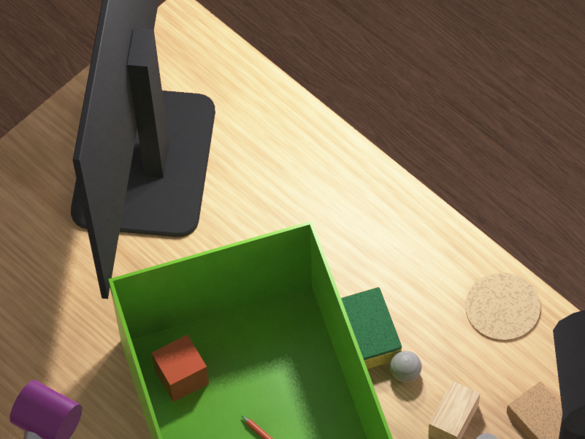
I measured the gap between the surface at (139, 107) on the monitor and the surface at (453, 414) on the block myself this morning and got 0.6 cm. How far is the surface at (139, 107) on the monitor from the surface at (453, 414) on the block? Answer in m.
About 0.6 m, going by the photo. Is 0.6 cm a typo?
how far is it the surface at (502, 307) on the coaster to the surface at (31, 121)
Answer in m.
About 0.7 m.
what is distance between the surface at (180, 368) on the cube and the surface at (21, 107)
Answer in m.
About 1.2 m.
